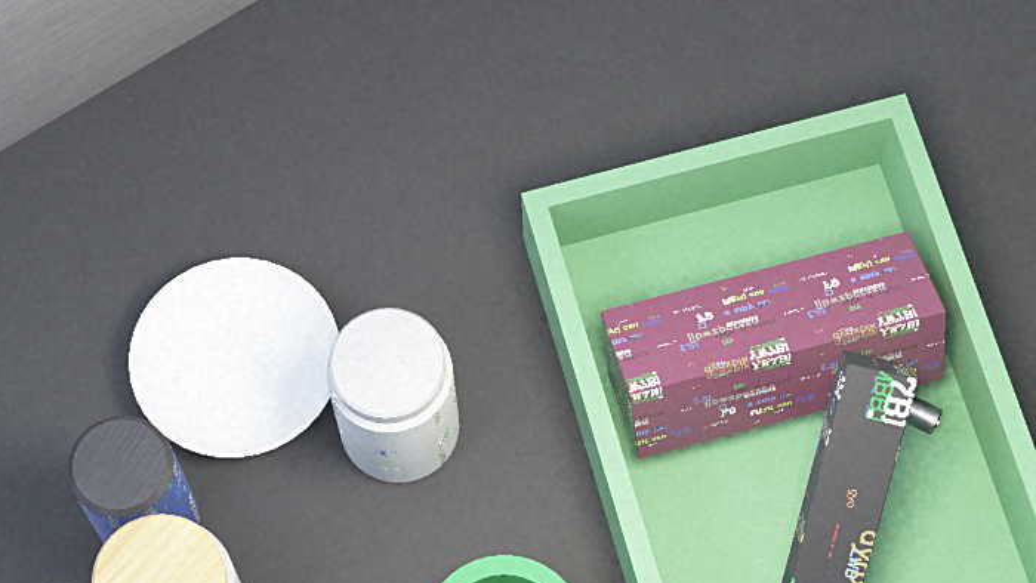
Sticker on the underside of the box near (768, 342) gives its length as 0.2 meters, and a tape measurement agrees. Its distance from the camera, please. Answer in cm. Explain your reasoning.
Physical size = 20.0 cm (from the question)
Edge pixels: (613, 386), (940, 300)
Apparent size = √((940 − 613)² + (386 − 300)²) = 338 px
Focal length ≈ 2590 px
Distance from the camera = focal length × physical size ÷ apparent size = 2590 × 20.0 ÷ 338 = 153.3 cm
